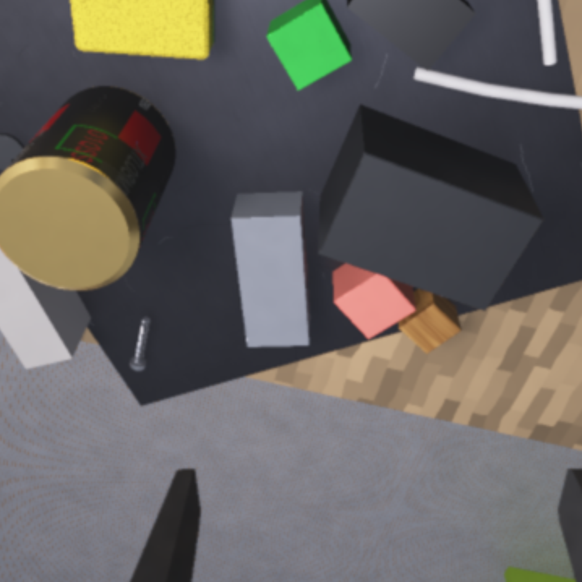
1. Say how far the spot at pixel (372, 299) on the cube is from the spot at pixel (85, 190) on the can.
about 0.193 m
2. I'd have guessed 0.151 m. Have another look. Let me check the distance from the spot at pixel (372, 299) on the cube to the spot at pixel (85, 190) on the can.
about 0.193 m
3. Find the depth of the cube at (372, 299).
about 0.458 m
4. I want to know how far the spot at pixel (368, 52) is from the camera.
about 0.41 m
